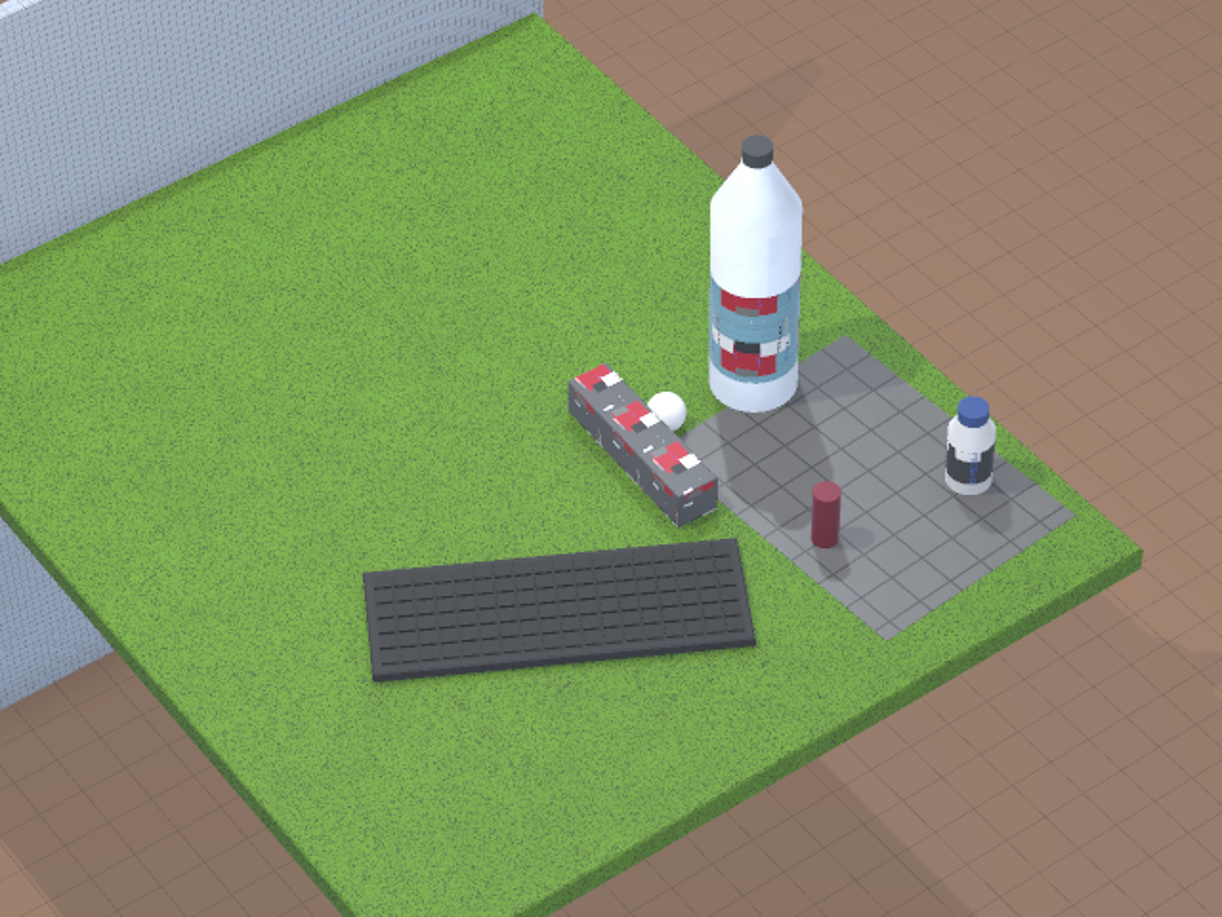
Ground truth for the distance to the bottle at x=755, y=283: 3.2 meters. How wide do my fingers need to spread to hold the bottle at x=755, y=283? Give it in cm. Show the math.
Distance = 320.0 cm (from the question)
Edges: (711, 274), (799, 274)
Size in pixels = 799 − 711 = 88 px
Focal length ≈ 3940 px
Actual size = distance × size in pixels ÷ focal length = 320.0 × 88 ÷ 3940 = 7.1 cm
